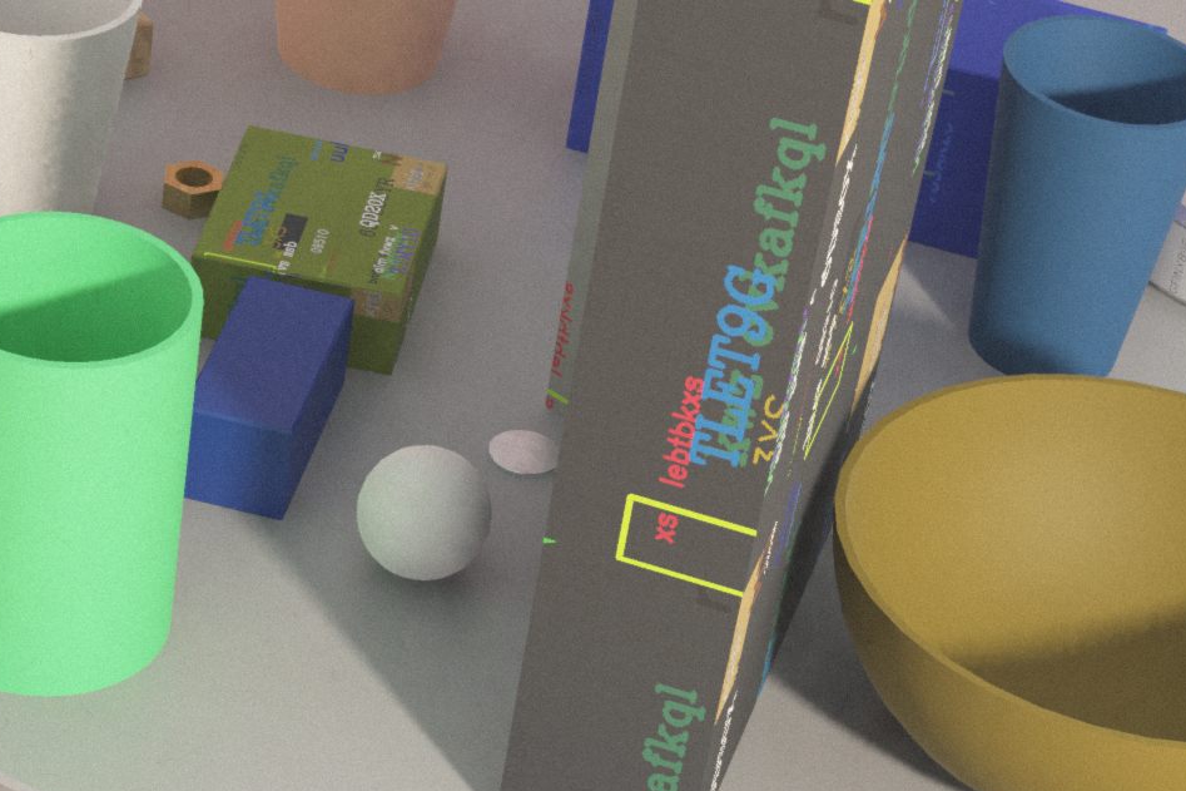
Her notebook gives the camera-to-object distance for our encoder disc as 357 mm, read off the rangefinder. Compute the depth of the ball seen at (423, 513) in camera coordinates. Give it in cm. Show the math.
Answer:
True size ≈ 3.9 cm
Endpoints: (376, 465), (471, 560)
Size in the image = sqrt((471 - 376)^2 + (560 - 465)^2) = 134 px
Focal length ≈ 3830 px
Depth = focal length * true size / size in the image = 3830 * 3.9 / 134 = 111.5 cm
